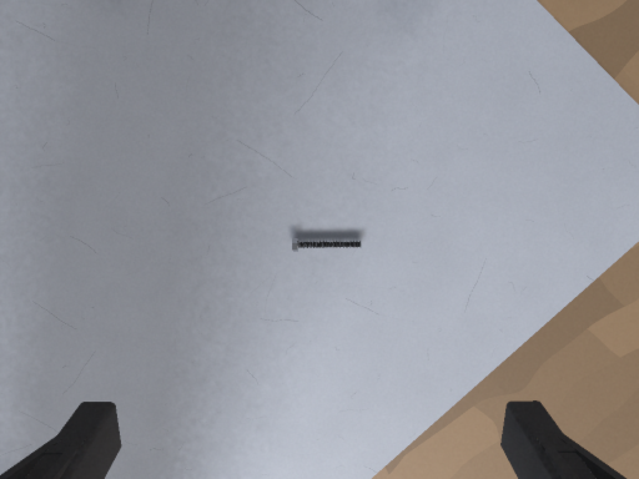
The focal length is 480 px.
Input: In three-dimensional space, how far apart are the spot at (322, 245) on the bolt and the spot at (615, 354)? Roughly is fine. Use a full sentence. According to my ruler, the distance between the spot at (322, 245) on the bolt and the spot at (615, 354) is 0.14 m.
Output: Between the spot at (322, 245) on the bolt and the spot at (615, 354), the distance is 0.14 m.
